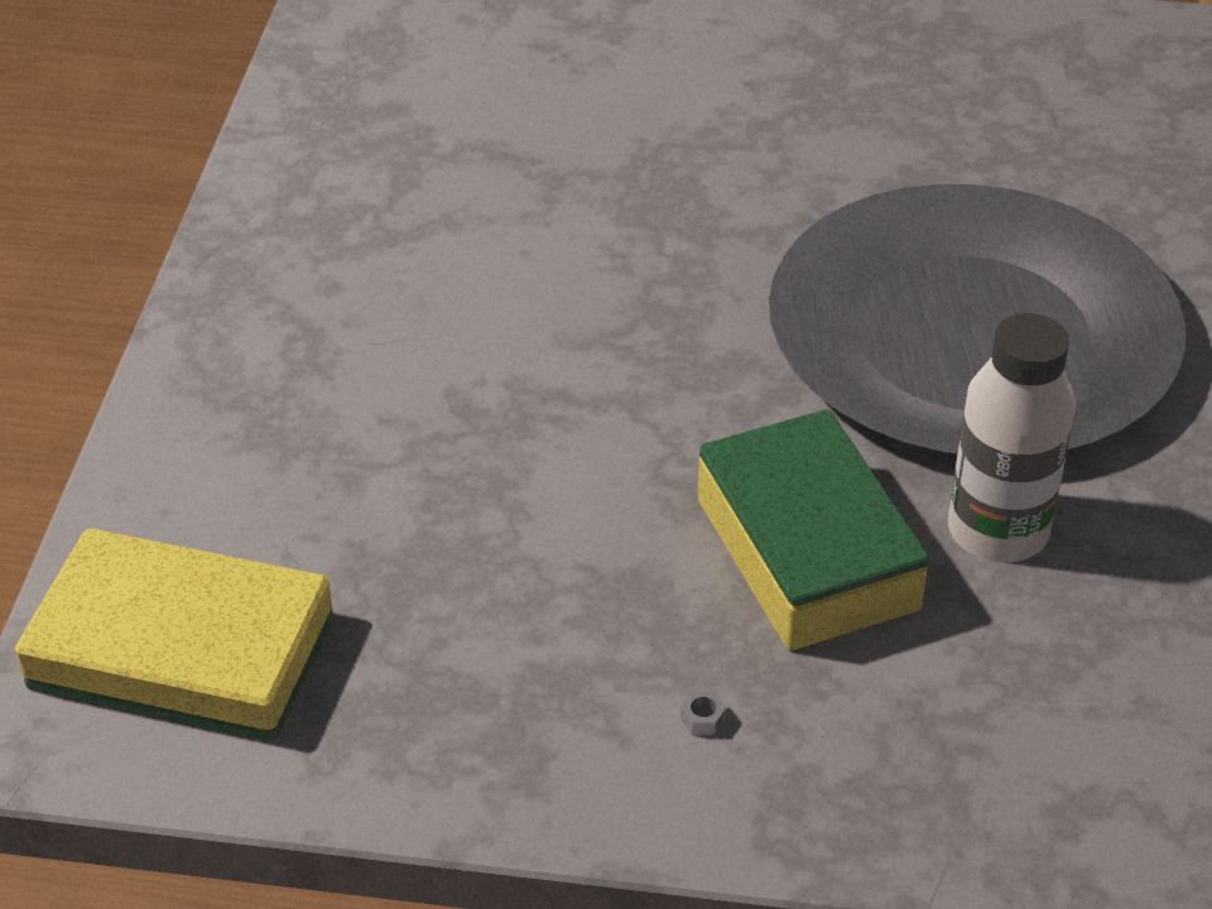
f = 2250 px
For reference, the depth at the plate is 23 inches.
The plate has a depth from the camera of 23 inches.
